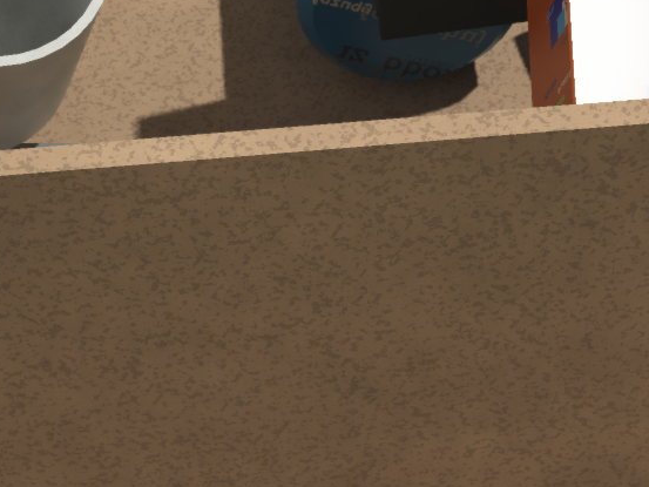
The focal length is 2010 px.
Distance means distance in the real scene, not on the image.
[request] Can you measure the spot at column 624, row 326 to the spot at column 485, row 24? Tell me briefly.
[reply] Somewhere around 16.8 cm.
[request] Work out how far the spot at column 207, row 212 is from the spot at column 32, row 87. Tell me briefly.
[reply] They're about 12.3 cm apart.
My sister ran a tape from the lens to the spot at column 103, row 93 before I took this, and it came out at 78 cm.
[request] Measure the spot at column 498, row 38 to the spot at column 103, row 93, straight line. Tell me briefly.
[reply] Straight line: 15.3 cm.
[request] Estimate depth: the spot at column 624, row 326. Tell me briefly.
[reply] The depth is 53.5 cm.
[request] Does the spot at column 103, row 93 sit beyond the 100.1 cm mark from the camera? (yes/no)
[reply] no
